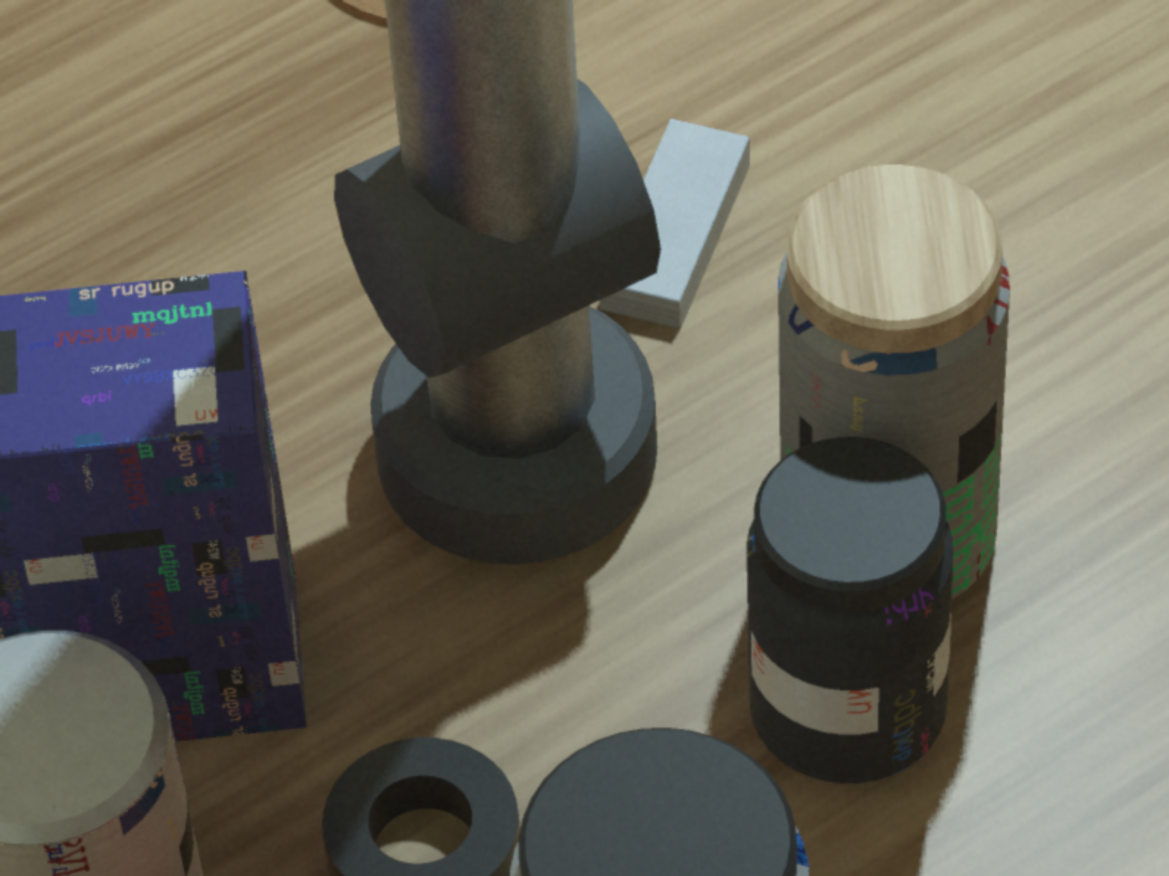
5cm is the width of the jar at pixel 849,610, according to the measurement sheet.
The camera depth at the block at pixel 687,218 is 123cm.
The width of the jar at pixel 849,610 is 5cm.
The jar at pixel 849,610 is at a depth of 106cm.
